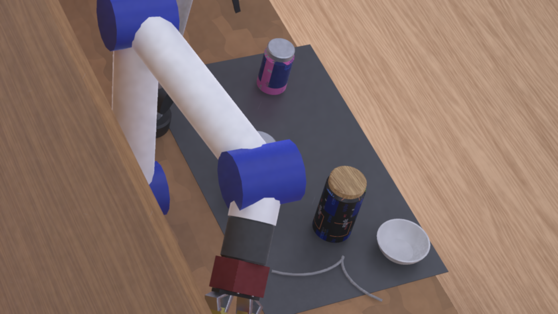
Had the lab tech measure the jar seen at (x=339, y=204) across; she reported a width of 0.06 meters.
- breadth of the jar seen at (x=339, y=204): 0.06 meters
